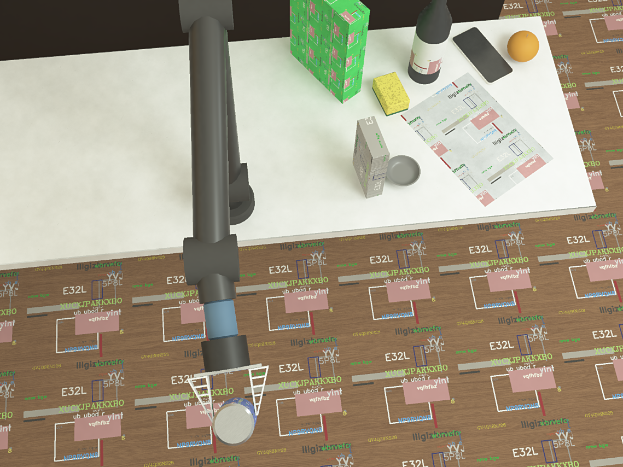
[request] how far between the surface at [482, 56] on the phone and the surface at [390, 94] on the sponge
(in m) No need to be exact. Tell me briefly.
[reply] About 0.3m.
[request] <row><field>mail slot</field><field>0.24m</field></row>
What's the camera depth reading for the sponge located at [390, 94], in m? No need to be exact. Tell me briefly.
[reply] Close to 1.9m.
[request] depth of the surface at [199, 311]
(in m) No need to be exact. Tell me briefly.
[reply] Estimated at 2.4m.
